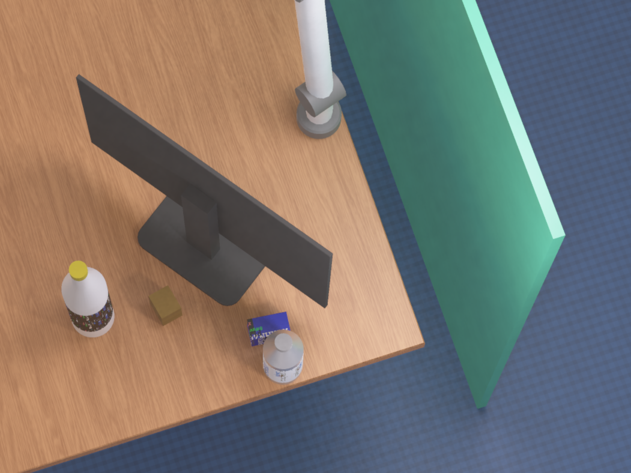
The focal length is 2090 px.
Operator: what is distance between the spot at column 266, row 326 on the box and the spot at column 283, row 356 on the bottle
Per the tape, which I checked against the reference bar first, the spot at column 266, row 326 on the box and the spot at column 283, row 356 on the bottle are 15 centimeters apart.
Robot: Straight line: 15 centimeters.
